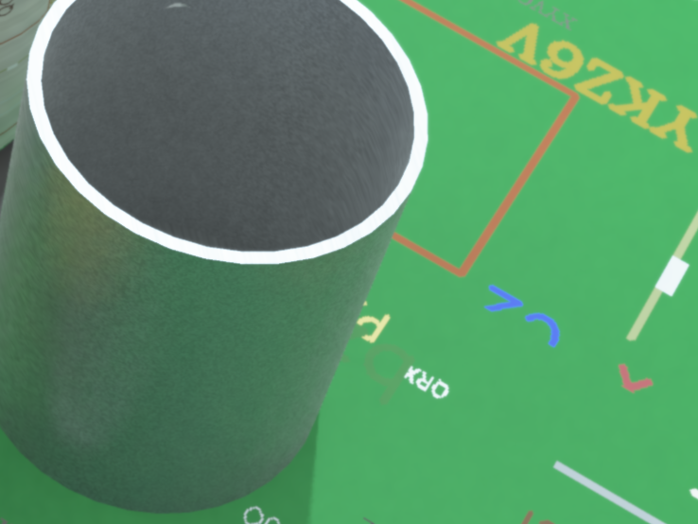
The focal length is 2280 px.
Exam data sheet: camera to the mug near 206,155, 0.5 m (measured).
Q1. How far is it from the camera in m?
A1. 0.5 m.

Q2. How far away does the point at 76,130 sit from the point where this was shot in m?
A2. Approx. 0.48 m.

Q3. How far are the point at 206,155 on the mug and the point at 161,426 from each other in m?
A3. Approx. 0.07 m.

